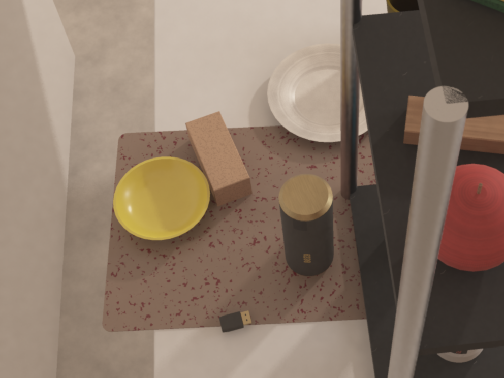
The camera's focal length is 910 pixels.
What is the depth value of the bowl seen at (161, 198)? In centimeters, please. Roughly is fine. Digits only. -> 104
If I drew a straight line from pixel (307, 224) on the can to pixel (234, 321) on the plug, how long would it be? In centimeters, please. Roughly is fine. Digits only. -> 15
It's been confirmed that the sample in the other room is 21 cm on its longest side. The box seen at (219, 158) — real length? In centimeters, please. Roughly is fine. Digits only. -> 11
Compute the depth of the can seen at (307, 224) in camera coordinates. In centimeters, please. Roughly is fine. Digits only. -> 88
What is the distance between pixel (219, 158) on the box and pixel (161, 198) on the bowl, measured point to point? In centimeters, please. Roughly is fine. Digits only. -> 8
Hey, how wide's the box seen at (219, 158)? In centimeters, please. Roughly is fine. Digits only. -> 4
